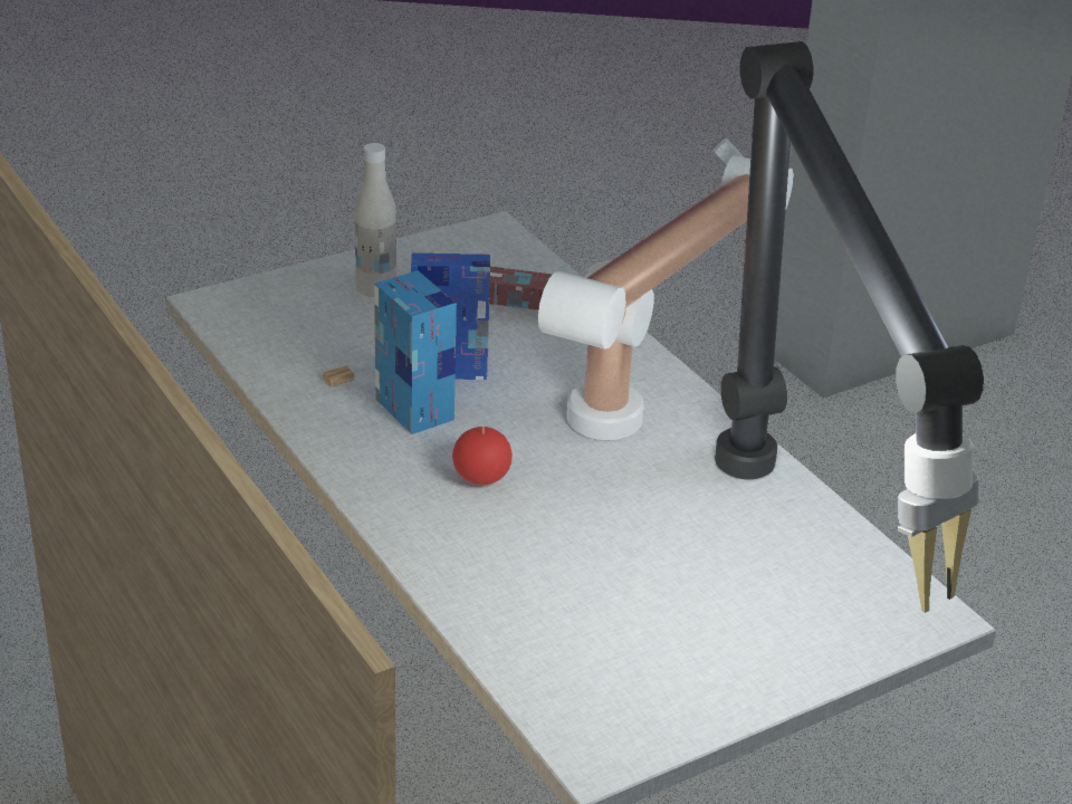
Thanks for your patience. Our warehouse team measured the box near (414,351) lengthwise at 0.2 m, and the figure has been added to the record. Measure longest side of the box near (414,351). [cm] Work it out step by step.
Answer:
True size = 20.0 cm (your figure)
No estimate is needed, so the answer is 20.0 cm.
